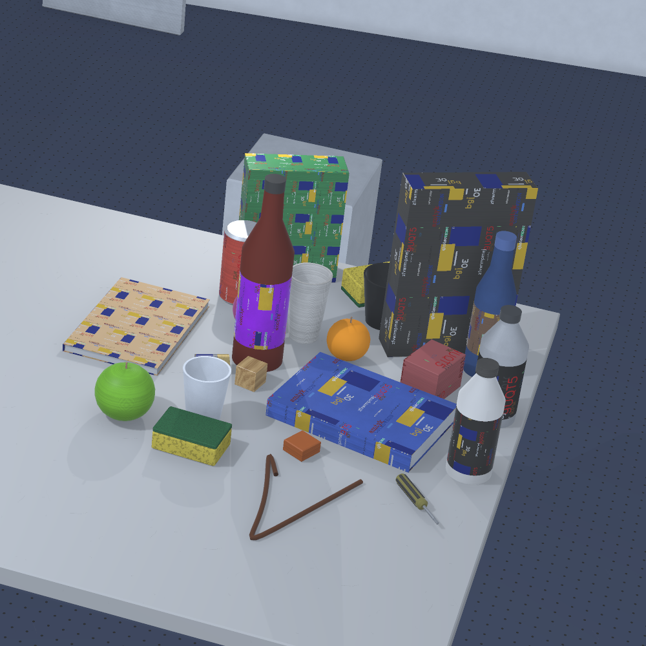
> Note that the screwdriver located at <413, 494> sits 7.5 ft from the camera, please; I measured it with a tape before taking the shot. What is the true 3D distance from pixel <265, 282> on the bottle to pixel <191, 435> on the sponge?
~0.9 ft
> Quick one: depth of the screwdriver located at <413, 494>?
7.5 ft
